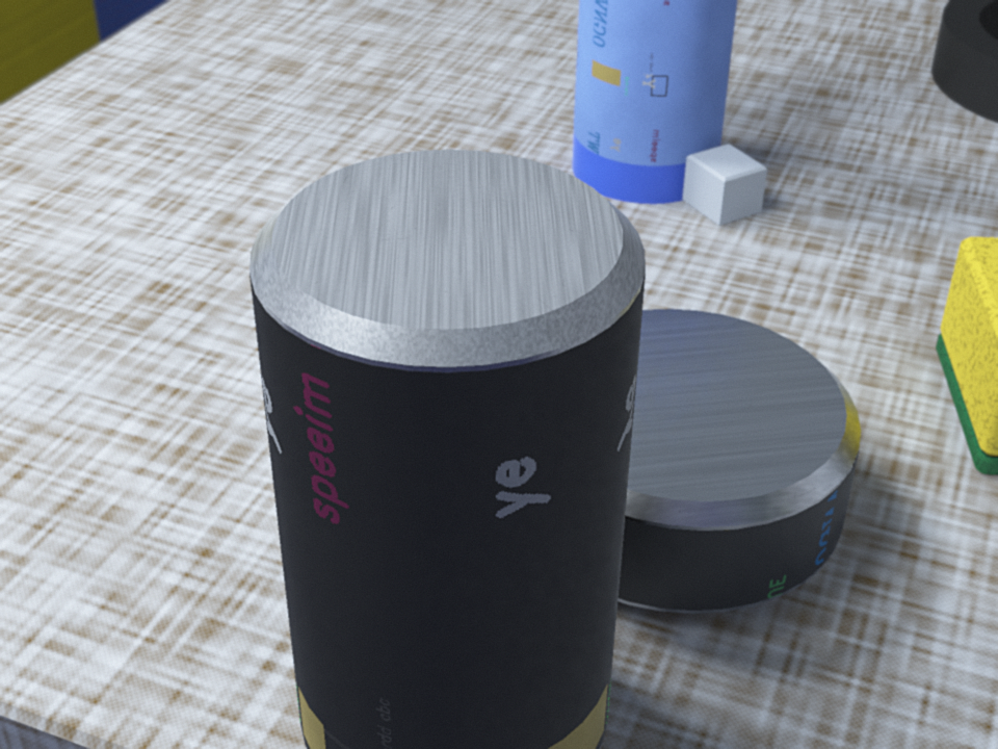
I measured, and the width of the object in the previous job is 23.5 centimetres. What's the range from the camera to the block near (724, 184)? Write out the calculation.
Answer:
True span ≈ 2.7 cm
Edge pixels: (684, 181), (763, 189)
Span in the image = √((763 − 684)² + (189 − 181)²) = 79 px
Focal length ≈ 1390 px
Depth = focal length × true span / span in the image = 1390 × 2.7 / 79 = 47.5 cm
